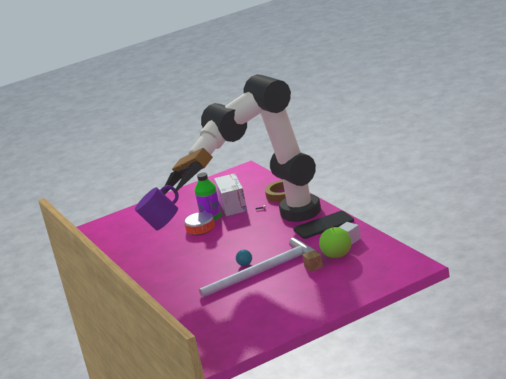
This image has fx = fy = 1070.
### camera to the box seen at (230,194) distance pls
3.13 m

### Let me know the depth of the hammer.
2.78 m

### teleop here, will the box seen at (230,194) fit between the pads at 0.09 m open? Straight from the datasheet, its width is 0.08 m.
Yep

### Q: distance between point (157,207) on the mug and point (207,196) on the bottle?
0.39 m

